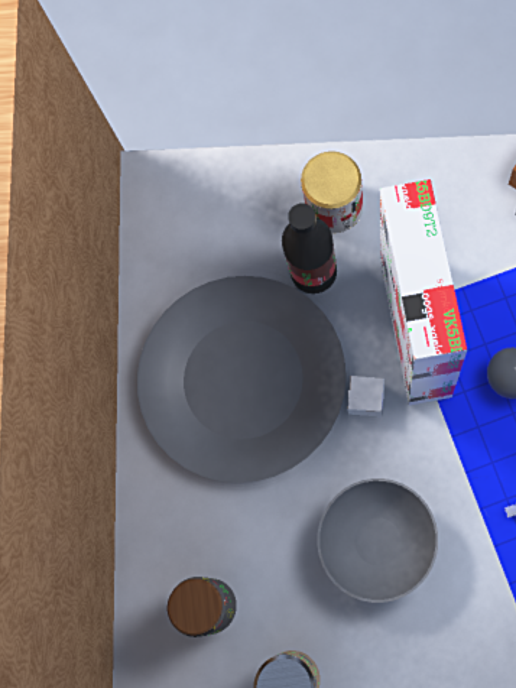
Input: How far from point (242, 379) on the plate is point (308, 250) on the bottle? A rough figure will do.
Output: 0.22 m
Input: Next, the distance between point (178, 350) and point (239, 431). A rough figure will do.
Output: 0.13 m
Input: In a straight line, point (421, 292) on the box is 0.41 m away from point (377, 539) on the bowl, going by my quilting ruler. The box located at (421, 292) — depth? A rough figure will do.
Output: 1.34 m
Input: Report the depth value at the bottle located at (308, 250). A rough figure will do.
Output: 1.51 m
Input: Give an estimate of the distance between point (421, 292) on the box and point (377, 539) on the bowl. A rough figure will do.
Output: 0.41 m
